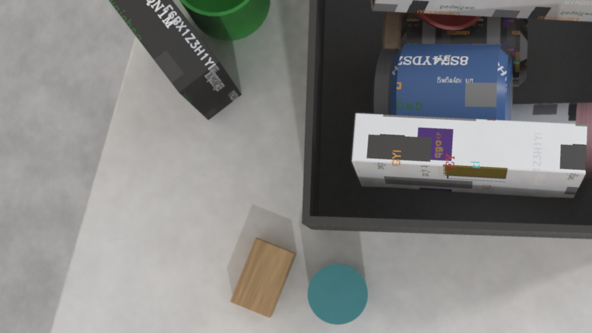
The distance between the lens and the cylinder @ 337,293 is 38.3 in.
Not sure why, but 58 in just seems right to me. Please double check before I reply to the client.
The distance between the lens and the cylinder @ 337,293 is 38.3 in.
